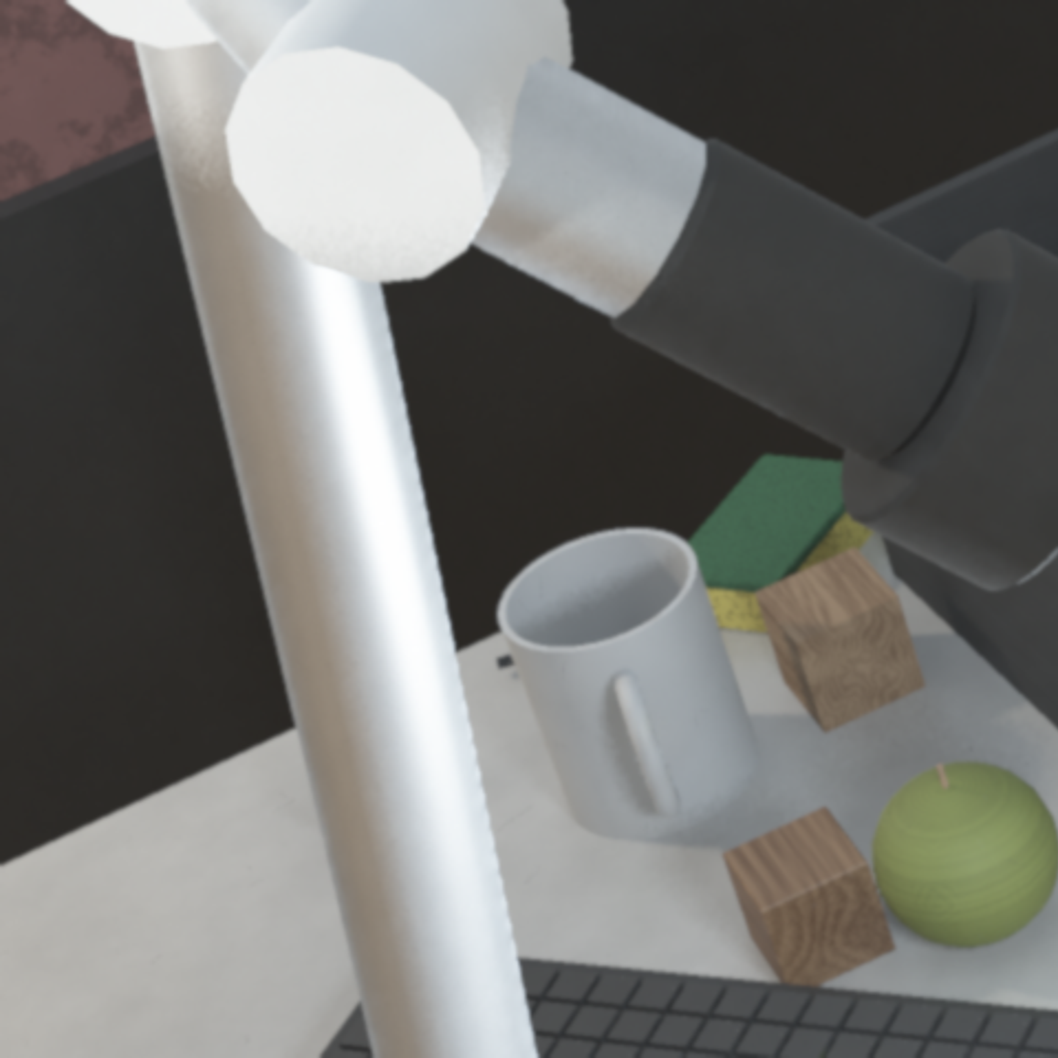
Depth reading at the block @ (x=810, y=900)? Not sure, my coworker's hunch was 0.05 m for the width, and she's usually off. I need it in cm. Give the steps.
Physical size ≈ 5.4 cm
Edges: (747, 929), (869, 873)
Size in pixels = √((869 - 747)² + (929 - 873)²) = 134 px
Focal length ≈ 4000 px
Distance = focal length × physical size / size in pixels = 4000 × 5.4 / 134 = 161.2 cm
